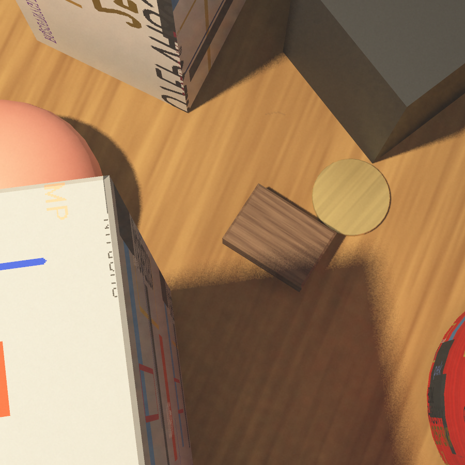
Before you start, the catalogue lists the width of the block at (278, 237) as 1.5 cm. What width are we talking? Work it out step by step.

Physical size: about 1.5 cm (as stated)
Answer: 1.5 cm
